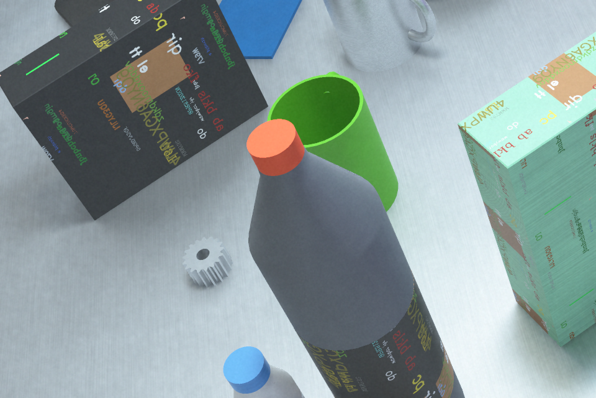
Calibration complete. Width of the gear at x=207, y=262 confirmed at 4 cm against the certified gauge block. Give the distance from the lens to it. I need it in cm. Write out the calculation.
Physical size ≈ 4.0 cm (from the question)
Edges: (189, 273), (226, 250)
Apparent size = √((226 - 189)² + (273 - 250)²) = 44 px
Focal length ≈ 1120 px
Distance = focal length · physical size / apparent size = 1120 · 4.0 / 44 = 101.8 cm
